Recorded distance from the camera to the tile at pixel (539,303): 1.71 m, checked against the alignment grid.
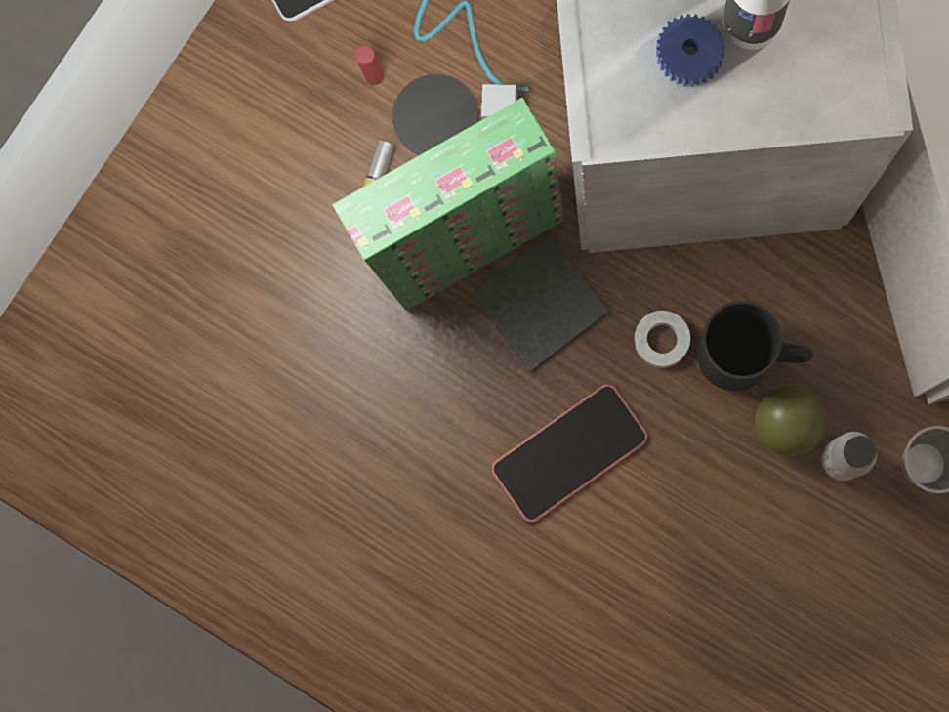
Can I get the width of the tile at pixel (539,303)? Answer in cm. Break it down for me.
Distance = 171.0 cm (your figure)
Endpoints: (501, 332), (578, 273)
Size in the image = sqrt((578 - 501)**2 + (332 - 273)**2) = 97 px
Focal length ~ 1650 px
Actual size = distance * size in the image / focal length = 171.0 * 97 / 1650 = 10.1 cm
